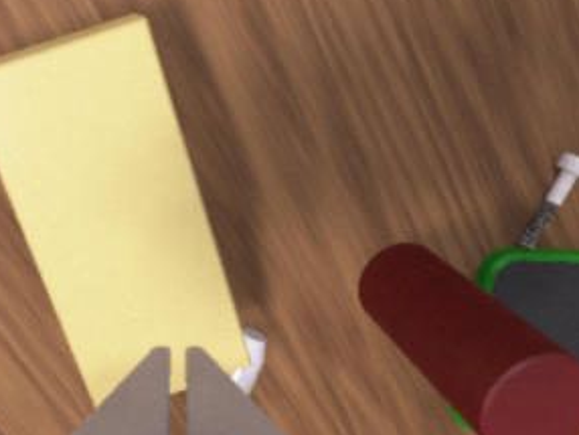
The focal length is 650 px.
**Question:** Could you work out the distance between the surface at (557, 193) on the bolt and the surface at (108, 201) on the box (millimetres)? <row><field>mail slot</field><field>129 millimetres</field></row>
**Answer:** approximately 149 millimetres

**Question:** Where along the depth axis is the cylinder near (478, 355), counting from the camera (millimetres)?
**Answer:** approximately 171 millimetres

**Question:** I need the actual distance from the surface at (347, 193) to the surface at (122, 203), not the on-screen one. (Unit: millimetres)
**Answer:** approximately 81 millimetres

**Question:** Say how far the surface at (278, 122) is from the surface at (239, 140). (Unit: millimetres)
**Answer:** approximately 13 millimetres

